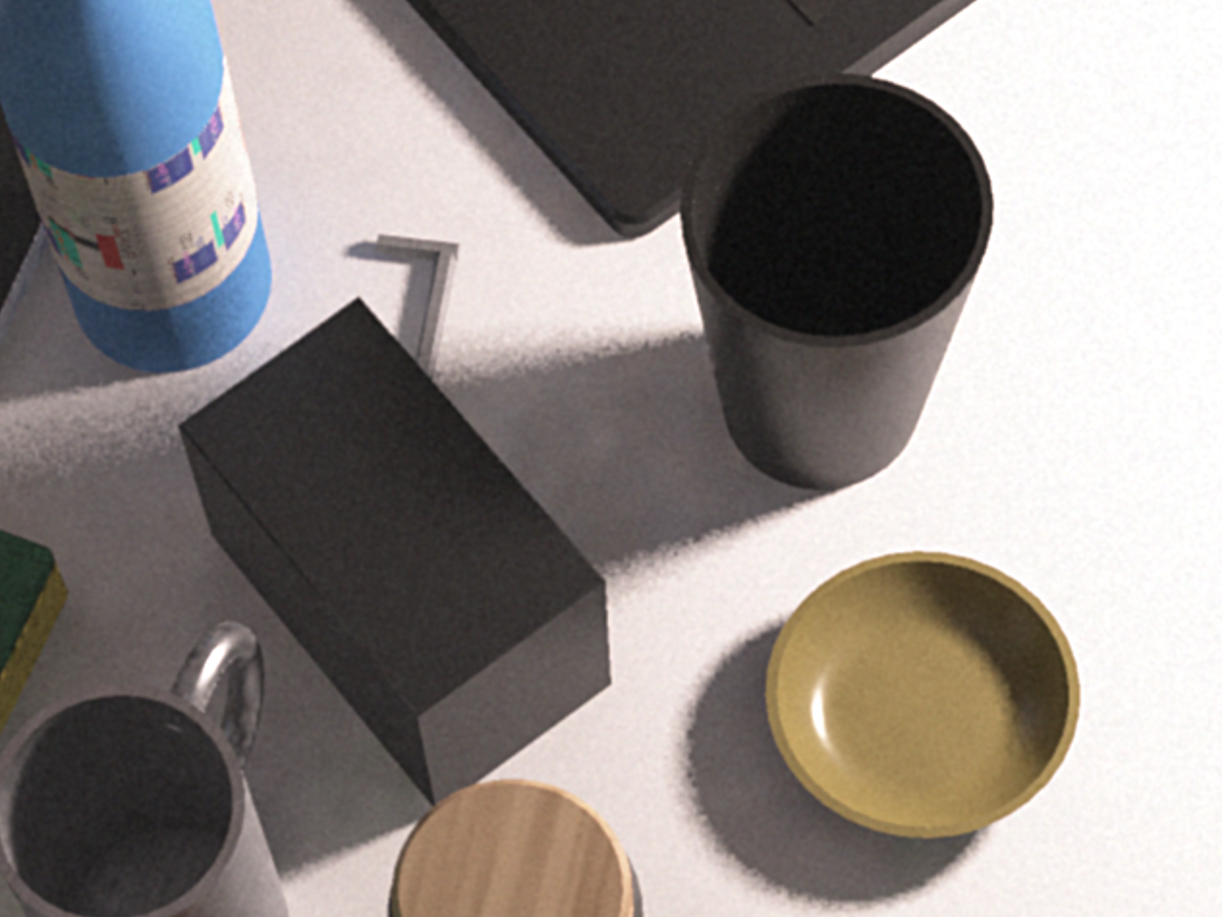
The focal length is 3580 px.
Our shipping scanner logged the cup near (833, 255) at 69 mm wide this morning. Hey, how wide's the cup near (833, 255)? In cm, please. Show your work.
True size ≈ 6.9 cm, as given
Answer: 6.9 cm
